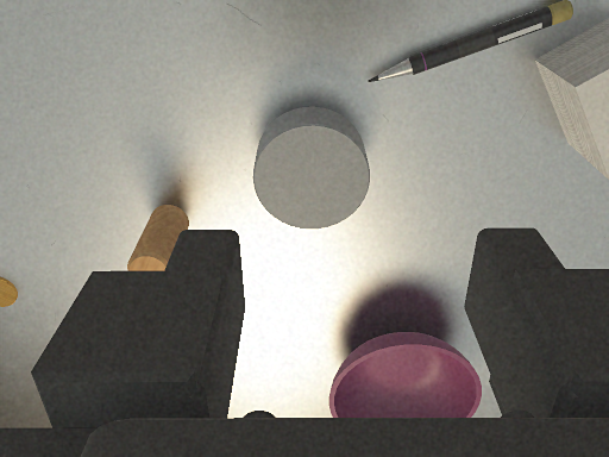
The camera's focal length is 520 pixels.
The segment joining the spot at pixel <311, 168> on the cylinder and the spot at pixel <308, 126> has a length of 19 mm.
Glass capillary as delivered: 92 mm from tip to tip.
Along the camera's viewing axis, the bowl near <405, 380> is 332 mm out.
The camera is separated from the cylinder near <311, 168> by 232 mm.
